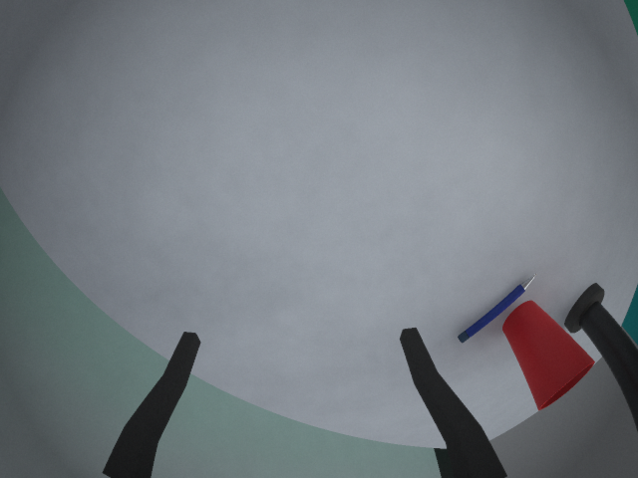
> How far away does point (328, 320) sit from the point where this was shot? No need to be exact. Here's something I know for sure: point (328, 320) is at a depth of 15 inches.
15 inches
